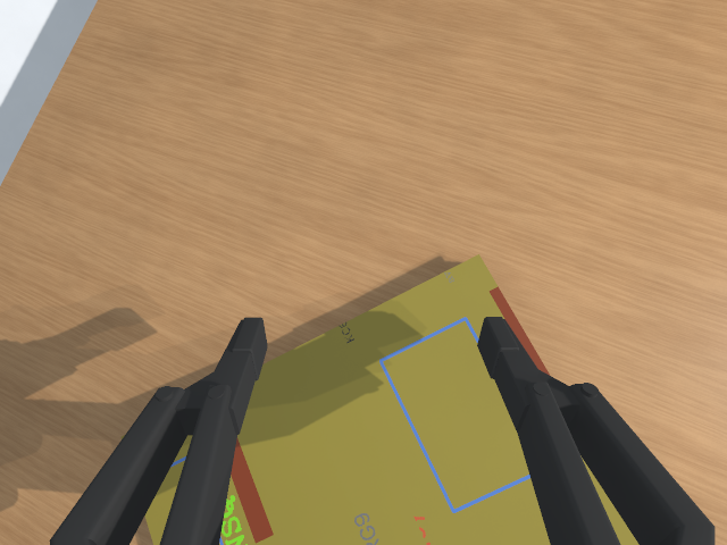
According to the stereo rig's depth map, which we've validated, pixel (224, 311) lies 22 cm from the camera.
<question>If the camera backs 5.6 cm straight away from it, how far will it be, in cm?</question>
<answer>27.6 cm</answer>
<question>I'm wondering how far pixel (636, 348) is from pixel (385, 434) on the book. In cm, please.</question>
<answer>13.6 cm</answer>
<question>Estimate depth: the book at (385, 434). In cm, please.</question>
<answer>18.4 cm</answer>
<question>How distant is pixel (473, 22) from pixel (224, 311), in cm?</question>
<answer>23.9 cm</answer>
